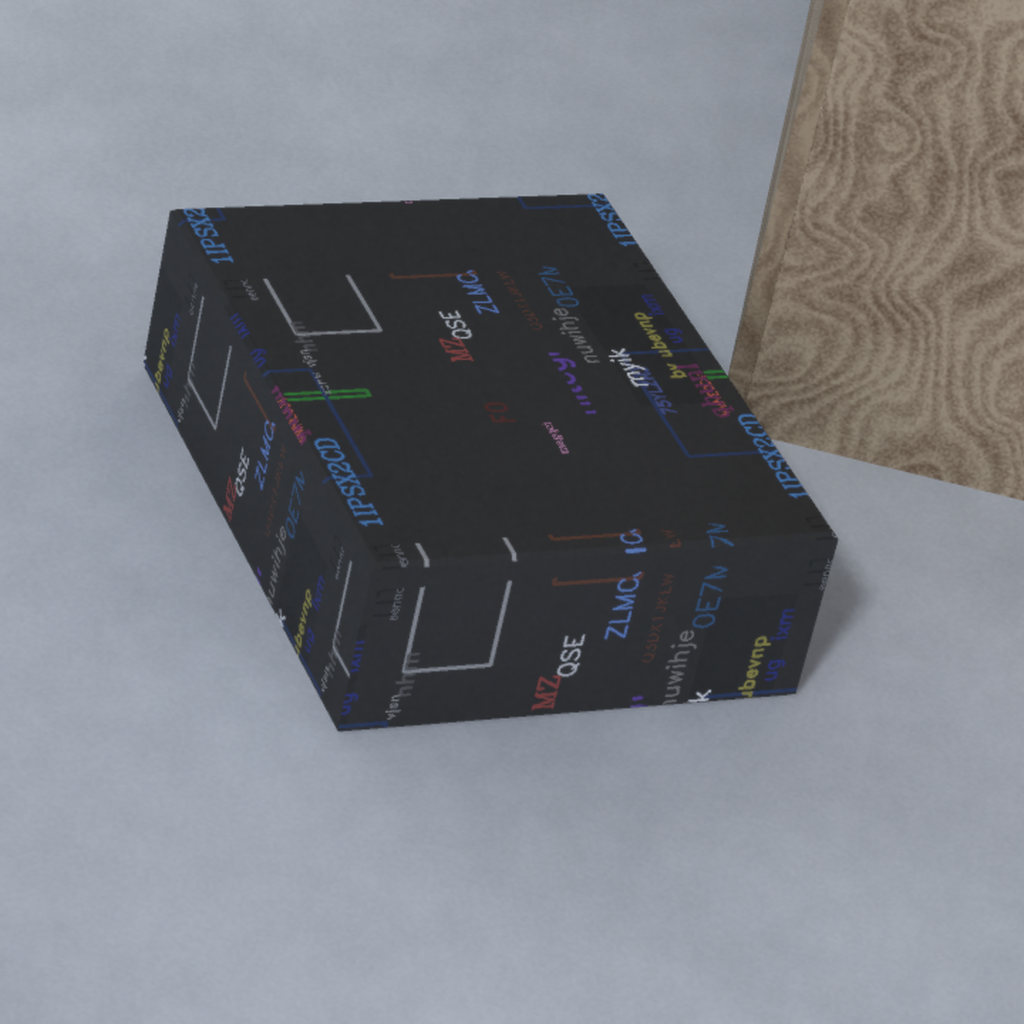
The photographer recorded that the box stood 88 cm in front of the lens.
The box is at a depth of 88 cm.
